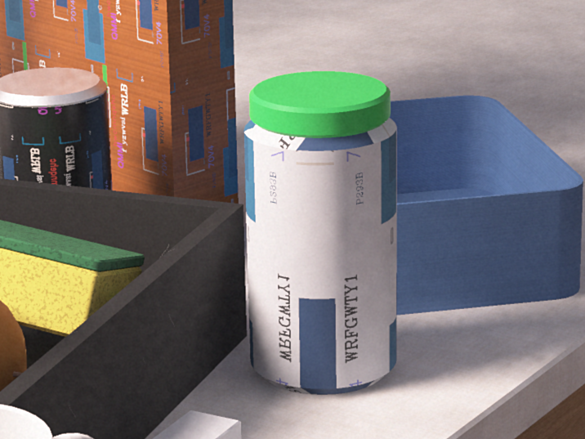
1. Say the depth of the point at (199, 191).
123.2 cm
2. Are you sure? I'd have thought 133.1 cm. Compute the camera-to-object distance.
123.2 cm
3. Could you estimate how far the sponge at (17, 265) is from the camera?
100.1 cm
